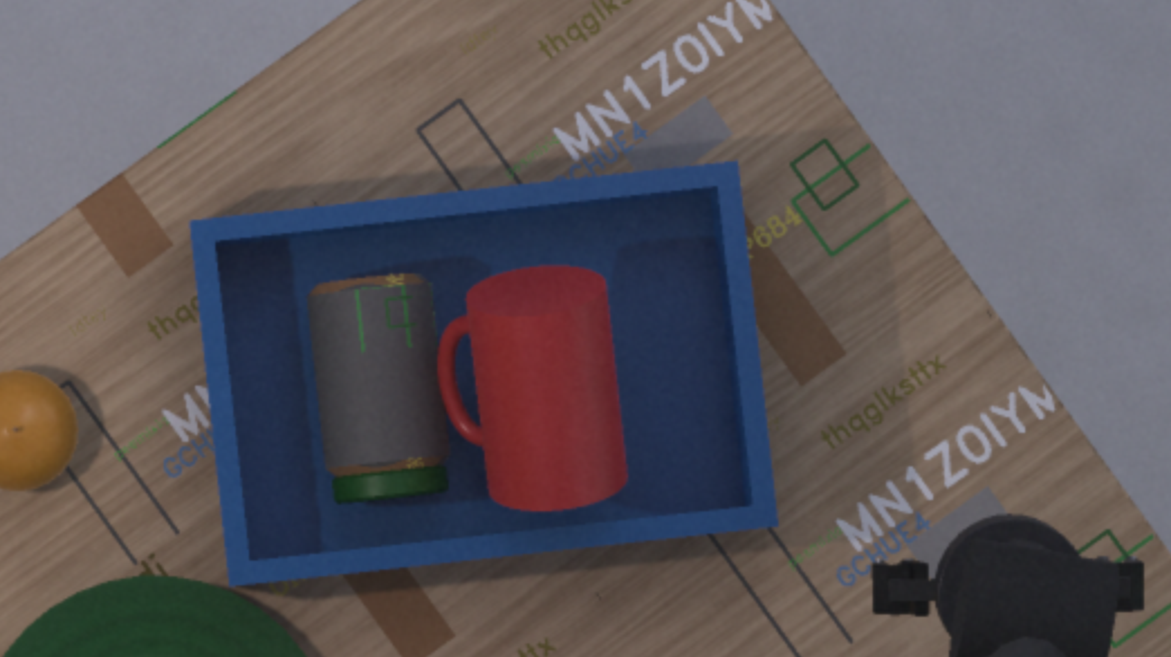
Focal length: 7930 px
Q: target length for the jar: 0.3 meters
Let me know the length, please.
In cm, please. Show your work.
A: Depth ≈ 431.2 cm
Endpoints: (367, 279), (391, 495)
Size in pixels = √((391 - 367)² + (495 - 279)²) = 217 px
Actual size = depth × size in pixels / focal length = 431.2 × 217 / 7930 = 11.8 cm
